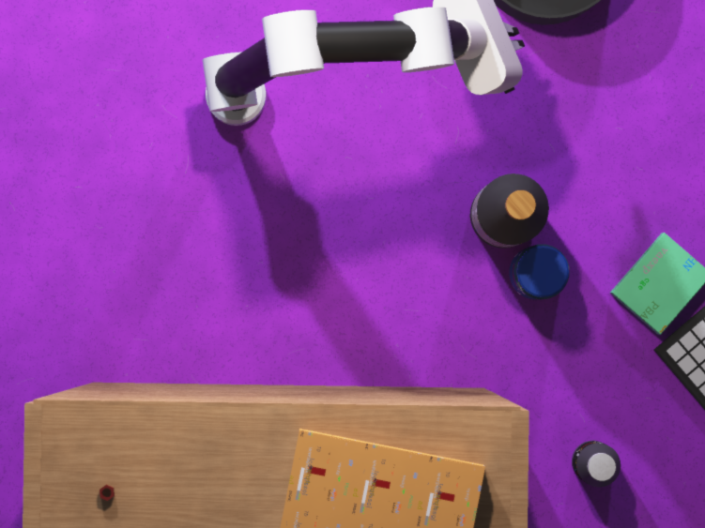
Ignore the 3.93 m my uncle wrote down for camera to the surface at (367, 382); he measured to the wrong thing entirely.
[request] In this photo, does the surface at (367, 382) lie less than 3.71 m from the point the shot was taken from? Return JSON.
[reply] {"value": true}
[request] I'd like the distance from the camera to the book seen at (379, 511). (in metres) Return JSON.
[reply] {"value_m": 2.46}
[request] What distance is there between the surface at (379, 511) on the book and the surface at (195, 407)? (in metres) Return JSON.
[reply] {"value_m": 0.19}
